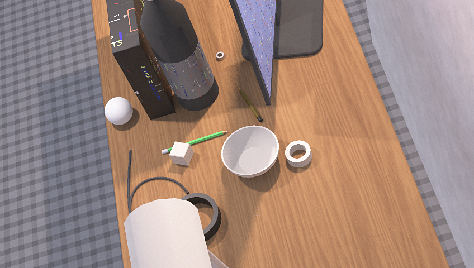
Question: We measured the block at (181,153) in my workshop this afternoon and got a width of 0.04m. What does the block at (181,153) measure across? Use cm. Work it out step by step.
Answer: Physical size ≈ 4.0 cm (from the question)
There's nothing to calculate: the width is 4.0 cm.
